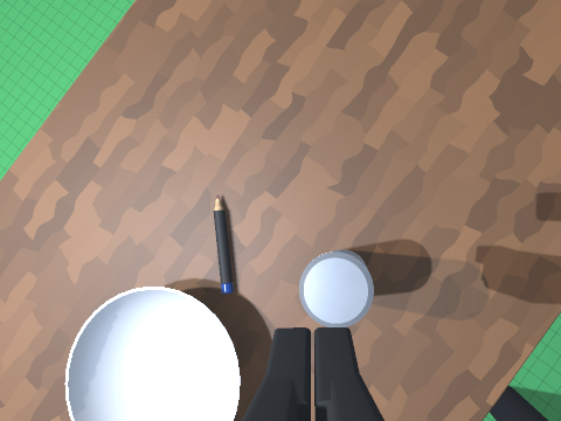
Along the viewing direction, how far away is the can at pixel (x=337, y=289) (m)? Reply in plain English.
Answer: Roughly 0.236 meters.
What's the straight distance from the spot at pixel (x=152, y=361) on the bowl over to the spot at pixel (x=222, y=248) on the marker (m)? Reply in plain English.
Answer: Straight line: 0.149 meters.
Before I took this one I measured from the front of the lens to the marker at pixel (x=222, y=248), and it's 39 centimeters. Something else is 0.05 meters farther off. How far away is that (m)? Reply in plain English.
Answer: That comes to 0.44 meters.
